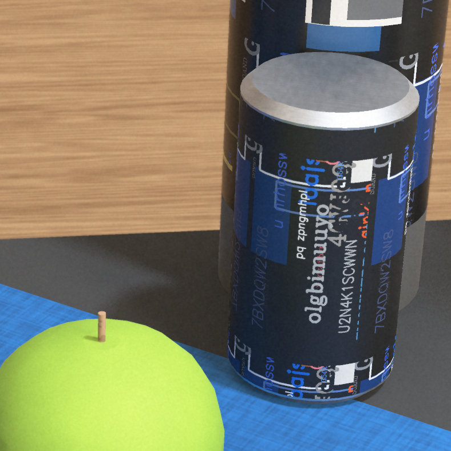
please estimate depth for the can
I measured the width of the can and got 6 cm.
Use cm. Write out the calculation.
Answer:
Actual span = 6.0 cm (your figure)
Opposite edges: (233, 223), (406, 232)
Span in pixels = sqrt((406 - 233)^2 + (232 - 223)^2) = 173 px
Focal length: about 1770 px
Depth = focal length * actual span / span in pixels = 1770 * 6.0 / 173 = 61.4 cm
